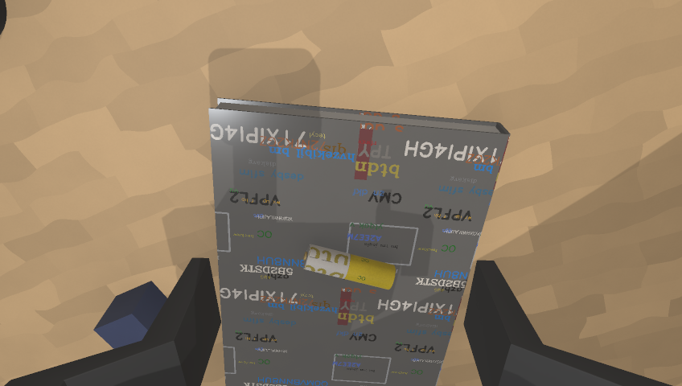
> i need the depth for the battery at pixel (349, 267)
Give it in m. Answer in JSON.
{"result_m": 0.236}
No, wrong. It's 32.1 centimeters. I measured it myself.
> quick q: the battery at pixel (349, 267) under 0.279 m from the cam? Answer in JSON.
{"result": false}
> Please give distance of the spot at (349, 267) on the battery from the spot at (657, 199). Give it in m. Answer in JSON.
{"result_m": 0.248}
